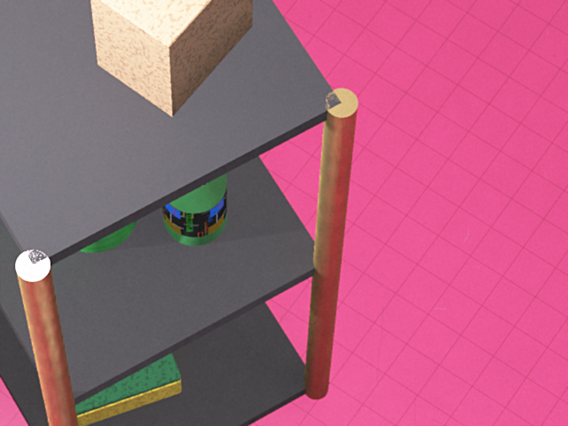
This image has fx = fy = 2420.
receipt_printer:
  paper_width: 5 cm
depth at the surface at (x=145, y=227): 170 cm
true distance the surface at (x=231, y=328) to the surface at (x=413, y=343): 15 cm
